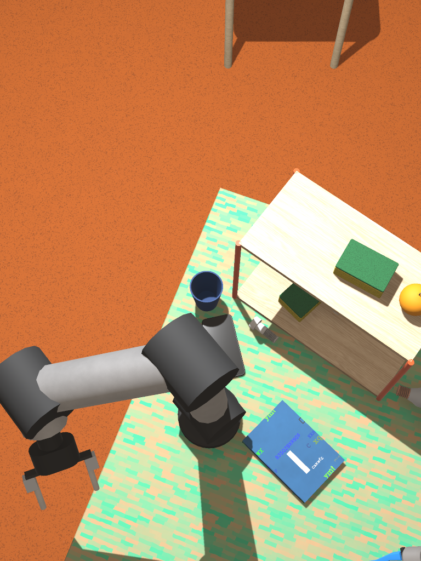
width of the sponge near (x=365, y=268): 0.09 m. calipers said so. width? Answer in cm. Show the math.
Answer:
Actual size ≈ 9.0 cm (as stated)
Answer: 9.0 cm
